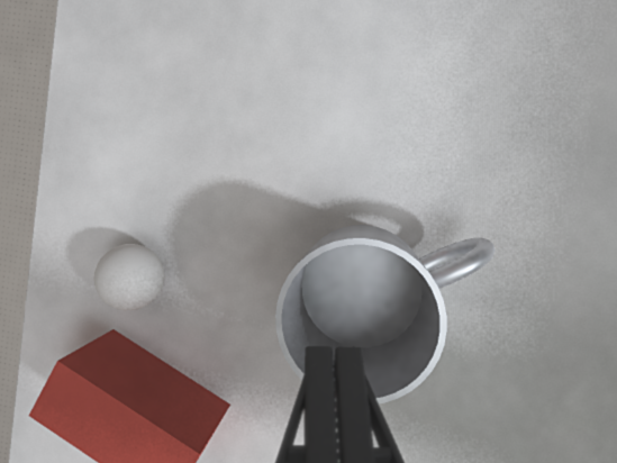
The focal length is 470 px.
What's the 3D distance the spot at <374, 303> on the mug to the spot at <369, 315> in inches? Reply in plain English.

Straight-line distance, the spot at <374, 303> on the mug to the spot at <369, 315>: 0.3 inches.

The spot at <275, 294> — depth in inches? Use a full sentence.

Measured from the camera, the spot at <275, 294> is 12.4 inches away.

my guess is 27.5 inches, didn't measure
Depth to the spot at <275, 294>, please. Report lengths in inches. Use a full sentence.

Along the camera's viewing axis, the spot at <275, 294> is 12.4 inches out.

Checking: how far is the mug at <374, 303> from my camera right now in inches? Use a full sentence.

The range from the camera to the mug at <374, 303> is 12 inches.

